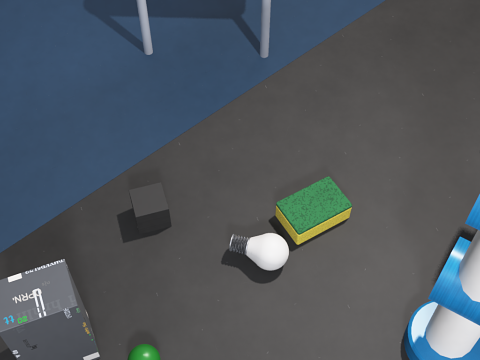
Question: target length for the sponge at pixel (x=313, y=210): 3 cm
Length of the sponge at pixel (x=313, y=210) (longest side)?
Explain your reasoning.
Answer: Distance ≈ 105.1 cm
Edges: (283, 225), (343, 193)
Apparent size = √((343 − 283)² + (225 − 193)²) = 68 px
Focal length ≈ 710 px
Physical size = distance × apparent size / focal length = 105.1 × 68 / 710 = 10.1 cm
